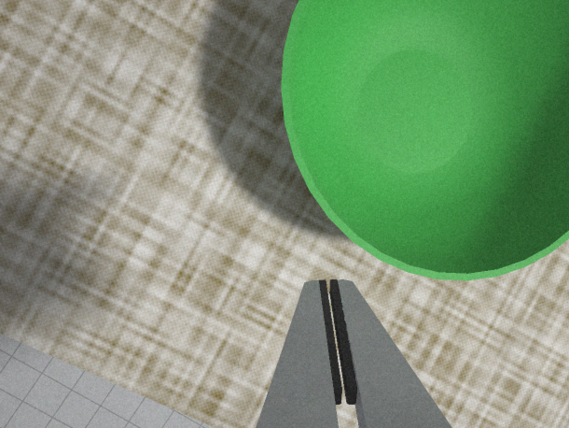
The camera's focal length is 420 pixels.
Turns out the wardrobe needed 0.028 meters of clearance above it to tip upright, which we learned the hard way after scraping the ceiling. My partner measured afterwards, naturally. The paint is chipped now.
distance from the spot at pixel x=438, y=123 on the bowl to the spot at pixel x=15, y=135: 0.205 meters.
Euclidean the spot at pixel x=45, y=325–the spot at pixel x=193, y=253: 0.077 meters.
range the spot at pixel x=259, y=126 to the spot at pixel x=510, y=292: 0.166 meters.
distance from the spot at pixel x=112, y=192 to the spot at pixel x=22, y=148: 0.044 meters.
